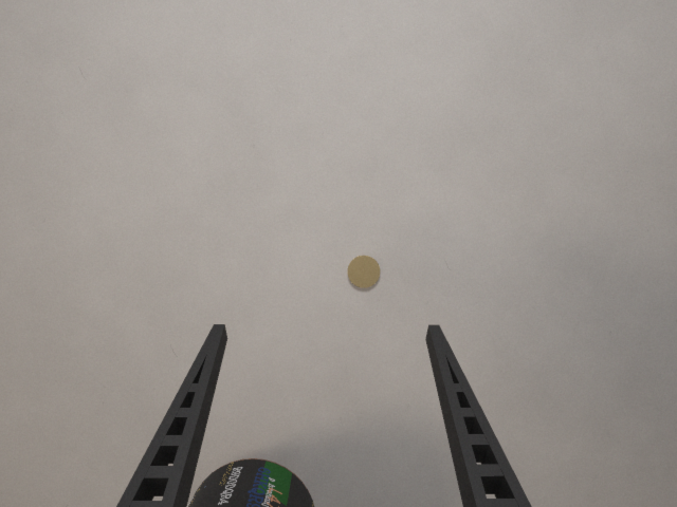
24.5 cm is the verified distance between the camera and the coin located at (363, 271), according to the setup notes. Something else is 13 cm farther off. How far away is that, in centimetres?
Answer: 37.5
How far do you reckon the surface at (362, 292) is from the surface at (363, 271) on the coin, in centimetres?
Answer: 1.2
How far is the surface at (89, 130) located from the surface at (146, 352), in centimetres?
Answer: 13.2
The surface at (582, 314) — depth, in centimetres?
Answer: 25
